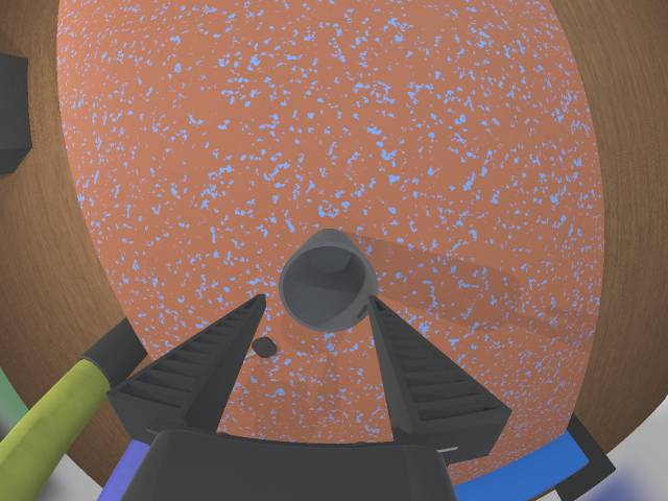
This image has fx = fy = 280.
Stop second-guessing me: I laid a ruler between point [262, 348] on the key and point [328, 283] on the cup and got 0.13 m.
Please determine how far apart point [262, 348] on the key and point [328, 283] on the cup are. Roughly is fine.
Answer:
0.13 m
